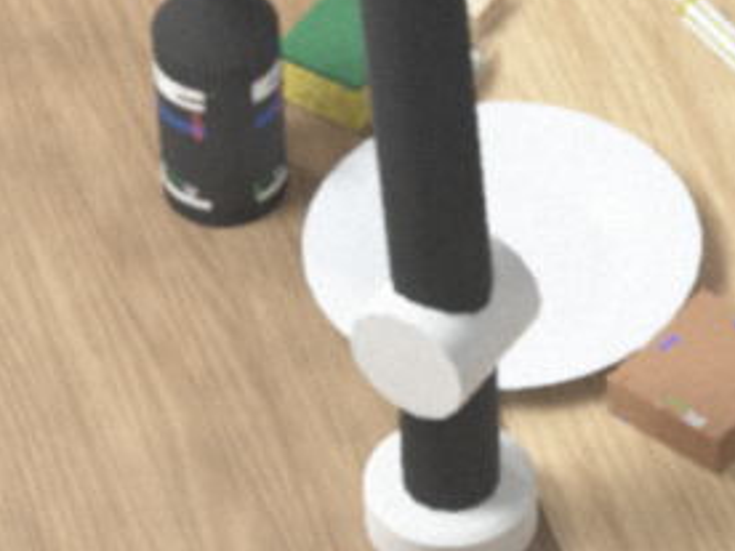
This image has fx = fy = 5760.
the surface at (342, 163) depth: 3.11 m.
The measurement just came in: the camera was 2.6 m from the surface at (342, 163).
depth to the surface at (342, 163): 2.6 m.
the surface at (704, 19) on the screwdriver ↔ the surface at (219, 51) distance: 0.26 m.
